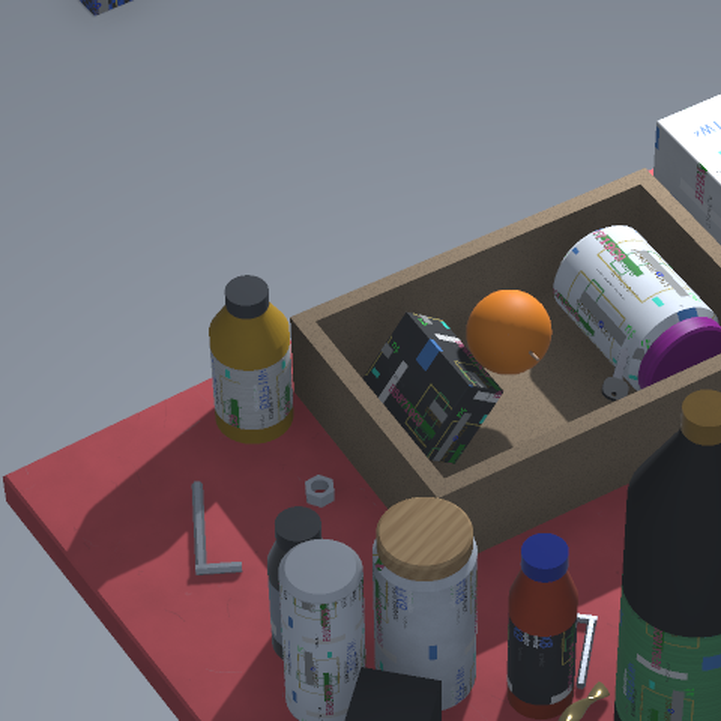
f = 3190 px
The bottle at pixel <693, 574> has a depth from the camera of 1.89 metres.
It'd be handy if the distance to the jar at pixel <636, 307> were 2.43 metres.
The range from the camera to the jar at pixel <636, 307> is 2.24 metres.
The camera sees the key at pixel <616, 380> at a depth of 2.22 metres.
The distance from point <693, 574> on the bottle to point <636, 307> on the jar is 0.39 metres.
